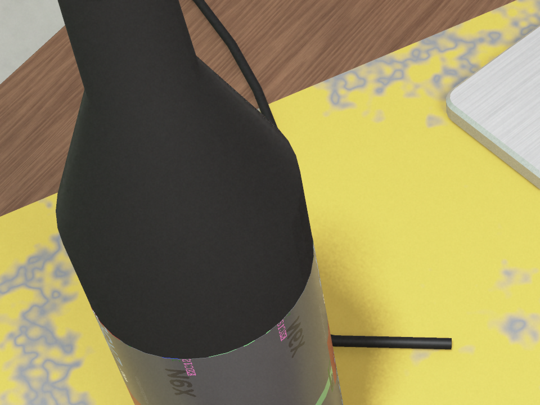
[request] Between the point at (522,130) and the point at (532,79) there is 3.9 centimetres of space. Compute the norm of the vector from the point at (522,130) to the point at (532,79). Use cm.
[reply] 3.9 centimetres
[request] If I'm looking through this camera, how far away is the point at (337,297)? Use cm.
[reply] 70.2 centimetres
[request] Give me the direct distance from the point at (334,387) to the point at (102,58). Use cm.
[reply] 23 centimetres
